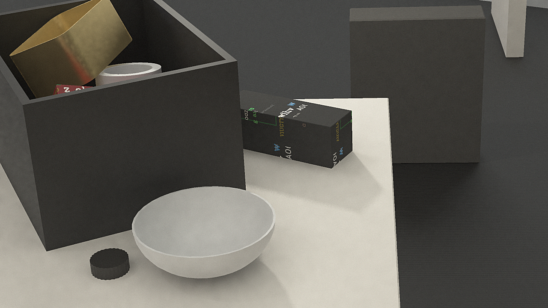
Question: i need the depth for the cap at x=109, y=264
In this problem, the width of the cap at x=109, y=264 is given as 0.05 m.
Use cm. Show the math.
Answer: Physical size ≈ 5.0 cm (your figure)
Edges: (90, 266), (129, 261)
Size in pixels = sqrt((129 - 90)^2 + (266 - 261)^2) = 39 px
Focal length ≈ 1070 px
Distance from the camera = focal length * physical size / size in pixels = 1070 * 5.0 / 39 = 137.2 cm
